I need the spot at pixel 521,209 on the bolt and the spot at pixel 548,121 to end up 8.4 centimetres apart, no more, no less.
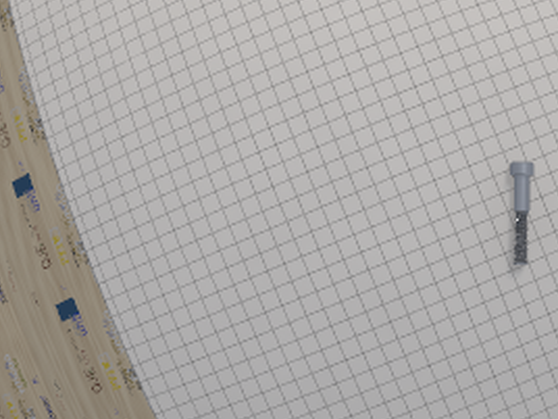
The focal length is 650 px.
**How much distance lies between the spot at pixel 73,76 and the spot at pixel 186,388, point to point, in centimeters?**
22.8 cm

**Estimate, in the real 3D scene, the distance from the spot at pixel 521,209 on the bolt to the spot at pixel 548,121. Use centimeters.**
6.2 cm

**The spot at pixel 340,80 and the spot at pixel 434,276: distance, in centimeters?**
13.8 cm

